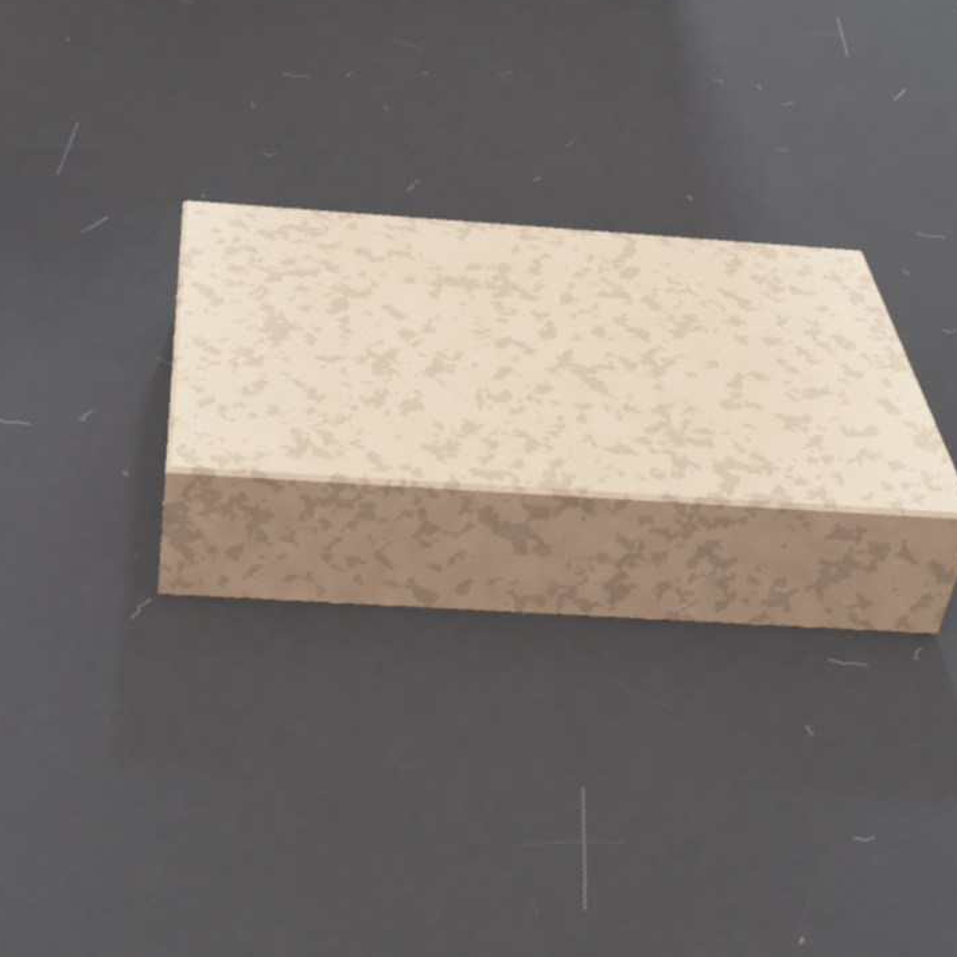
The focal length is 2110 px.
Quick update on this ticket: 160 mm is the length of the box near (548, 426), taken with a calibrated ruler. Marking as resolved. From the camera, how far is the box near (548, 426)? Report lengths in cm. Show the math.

Actual size = 16.0 cm (given)
Opposite edges: (171, 397), (944, 447)
Size in pixels = √((944 − 171)² + (447 − 397)²) = 775 px
Distance from the camera = focal length × actual size ÷ size in pixels = 2110 × 16.0 ÷ 775 = 43.6 cm
